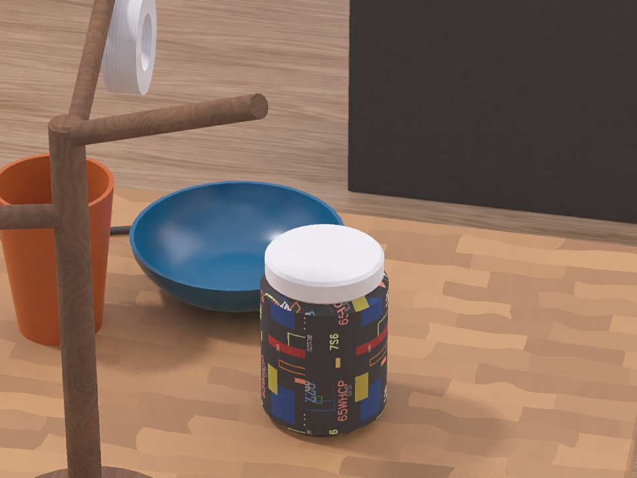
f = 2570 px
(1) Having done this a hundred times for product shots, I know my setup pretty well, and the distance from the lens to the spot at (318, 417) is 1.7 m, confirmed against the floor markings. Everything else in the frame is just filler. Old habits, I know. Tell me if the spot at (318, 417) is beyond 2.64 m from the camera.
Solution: no
